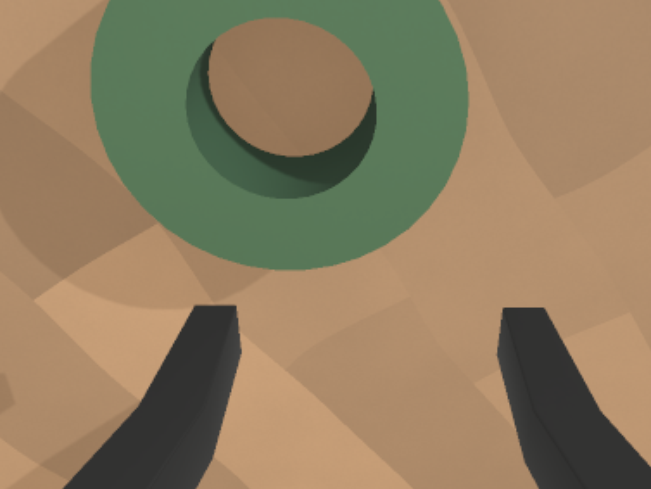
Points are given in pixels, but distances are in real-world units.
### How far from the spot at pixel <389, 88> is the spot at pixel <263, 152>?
about 1.4 inches

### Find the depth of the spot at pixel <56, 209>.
about 5.5 inches

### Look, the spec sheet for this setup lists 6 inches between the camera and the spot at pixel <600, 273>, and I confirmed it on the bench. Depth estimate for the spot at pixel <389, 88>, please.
about 4.3 inches

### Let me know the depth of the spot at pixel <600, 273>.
6 inches

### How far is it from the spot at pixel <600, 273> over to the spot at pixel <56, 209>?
about 5.1 inches

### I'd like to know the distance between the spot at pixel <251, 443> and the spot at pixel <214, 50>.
about 4.4 inches

